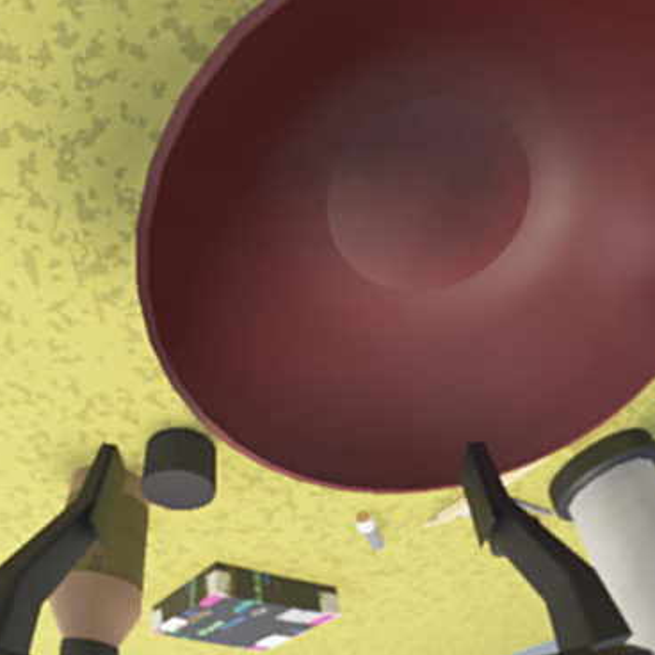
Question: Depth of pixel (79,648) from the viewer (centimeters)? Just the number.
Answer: 18

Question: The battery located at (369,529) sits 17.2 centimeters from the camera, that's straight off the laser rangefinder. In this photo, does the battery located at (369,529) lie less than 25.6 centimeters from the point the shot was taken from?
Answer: Yes.

